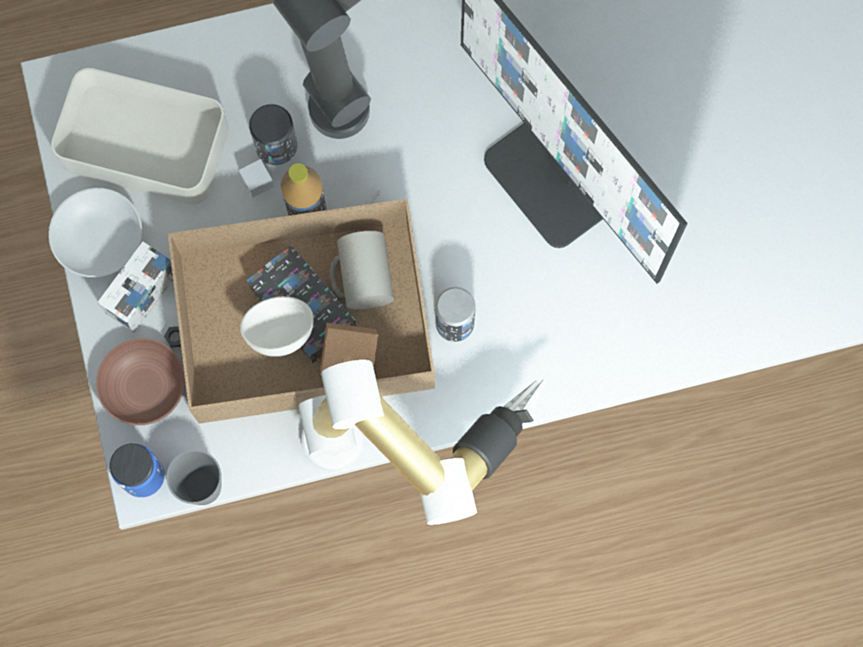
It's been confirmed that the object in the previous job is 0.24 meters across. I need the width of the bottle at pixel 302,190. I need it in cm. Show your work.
Depth ~ 287.8 cm
Endpoints: (282, 192), (321, 184)
Size in the image = sqrt((321 - 282)**2 + (192 - 184)**2) = 40 px
Focal length ~ 1760 px
True size = depth * size in the image / focal length = 287.8 * 40 / 1760 = 6.5 cm
